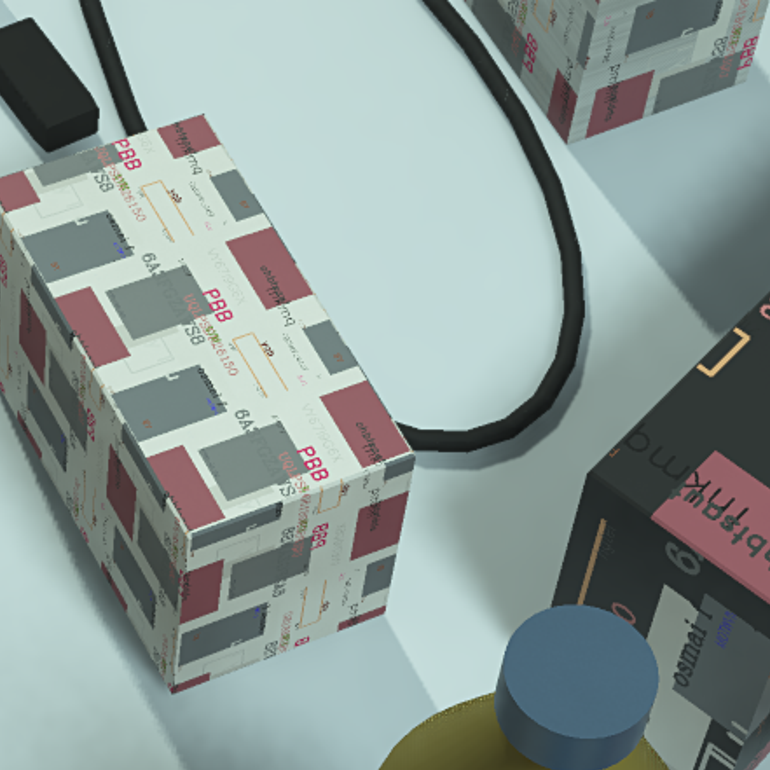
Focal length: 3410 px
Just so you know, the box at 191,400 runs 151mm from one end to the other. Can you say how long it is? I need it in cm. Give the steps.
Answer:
Real span = 15.1 cm (as stated)
No estimate is needed, so the answer is 15.1 cm.
